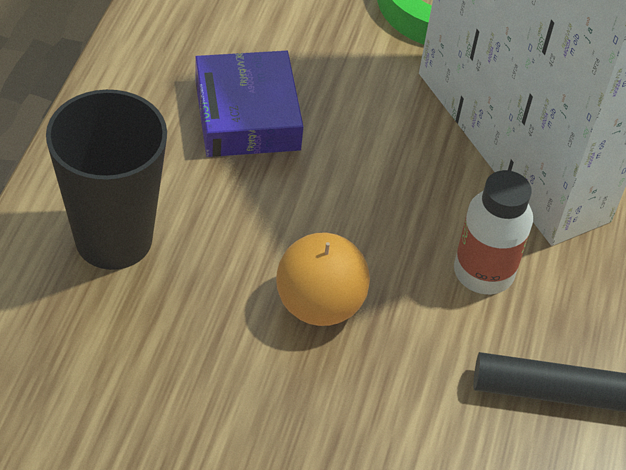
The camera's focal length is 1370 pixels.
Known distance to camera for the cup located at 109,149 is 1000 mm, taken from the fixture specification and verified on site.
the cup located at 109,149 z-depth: 1000 mm
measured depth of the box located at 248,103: 1087 mm
